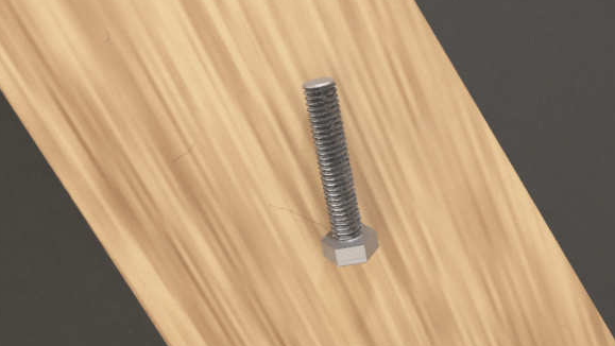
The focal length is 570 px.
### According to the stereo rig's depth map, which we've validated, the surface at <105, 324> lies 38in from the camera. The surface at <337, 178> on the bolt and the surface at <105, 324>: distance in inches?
Straight line: 34.7in.

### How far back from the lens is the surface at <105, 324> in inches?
That's given as 38in.

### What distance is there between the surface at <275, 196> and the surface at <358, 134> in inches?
Straight line: 1.6in.

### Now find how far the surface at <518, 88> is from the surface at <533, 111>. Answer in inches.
It comes to 0.4in.

